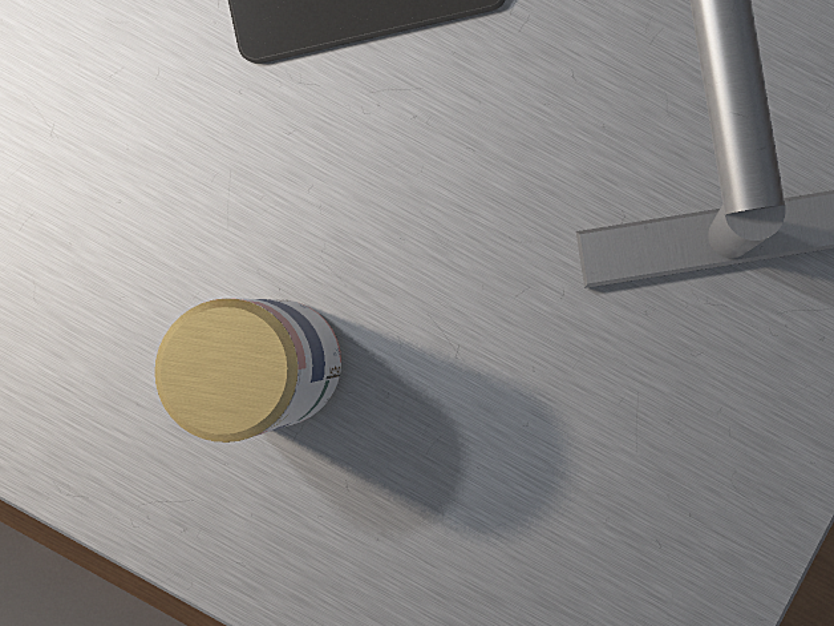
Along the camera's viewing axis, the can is 83 cm out.
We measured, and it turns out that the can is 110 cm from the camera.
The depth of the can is 110 cm.
